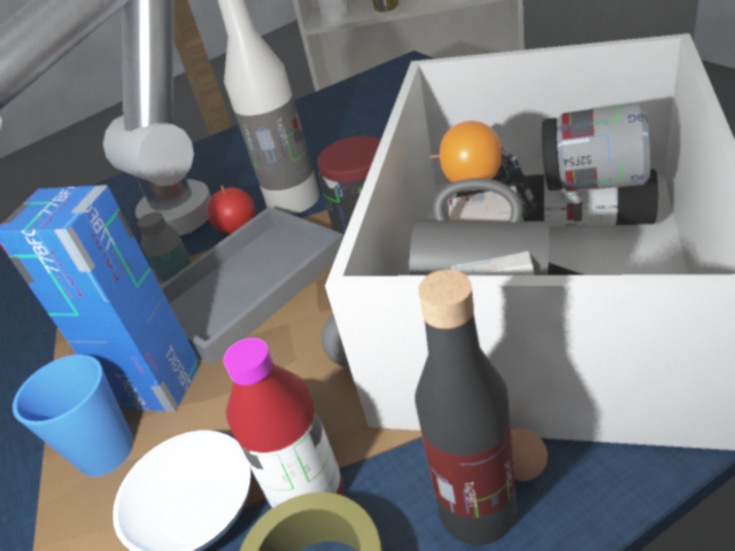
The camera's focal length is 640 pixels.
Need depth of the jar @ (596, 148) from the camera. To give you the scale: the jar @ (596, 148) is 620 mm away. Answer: 620 mm.
